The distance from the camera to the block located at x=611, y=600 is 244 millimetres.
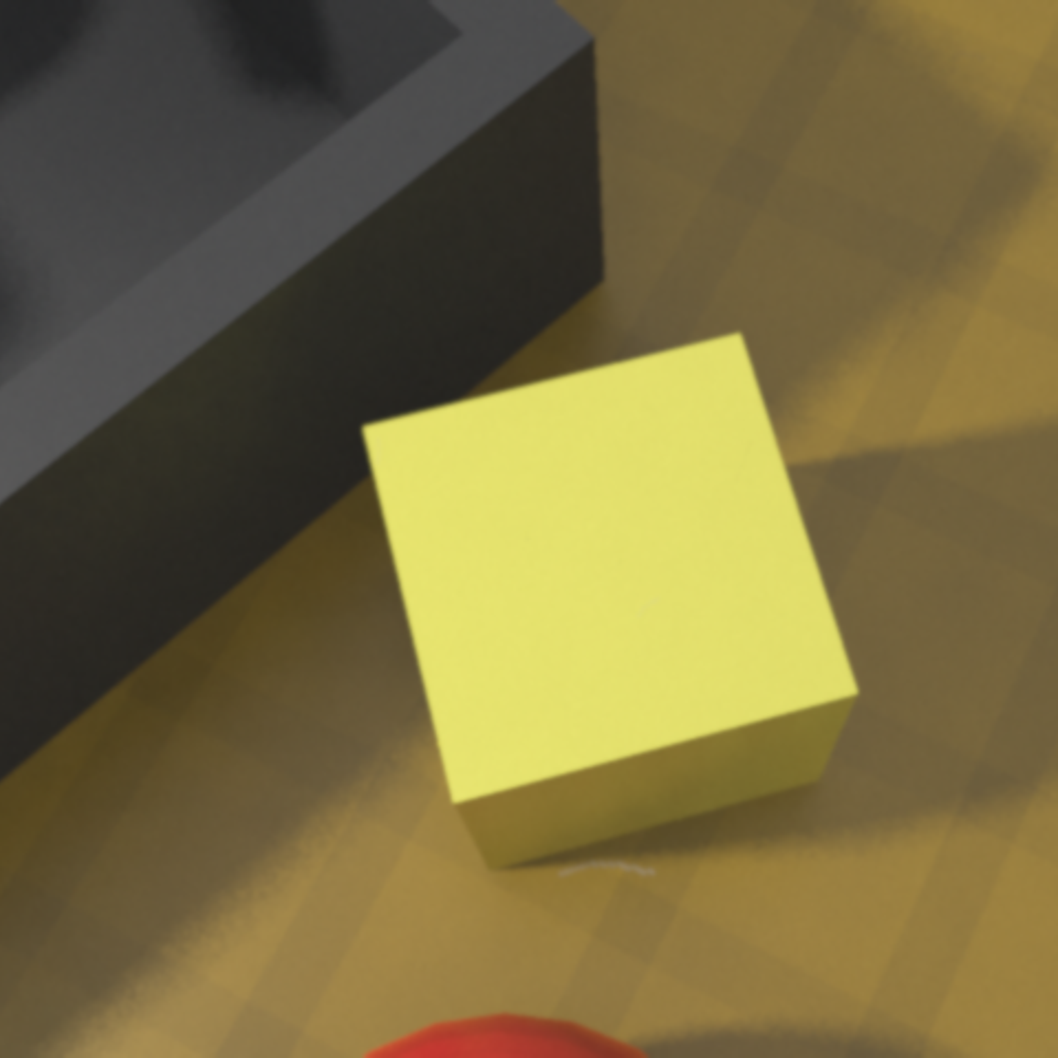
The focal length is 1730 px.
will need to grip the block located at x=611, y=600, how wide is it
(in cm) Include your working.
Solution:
Distance ~ 24.4 cm (given)
Opposite edges: (418, 650), (809, 553)
Apparent size = sqrt((809 - 418)**2 + (650 - 553)**2) = 403 px
Physical size = distance * apparent size / focal length = 24.4 * 403 / 1730 = 5.7 cm
